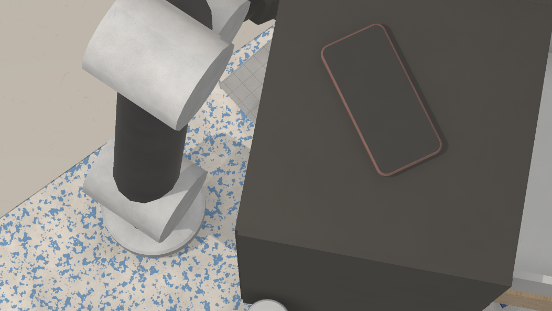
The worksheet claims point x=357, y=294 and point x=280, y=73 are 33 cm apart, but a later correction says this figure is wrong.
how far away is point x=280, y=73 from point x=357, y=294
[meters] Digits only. 0.36
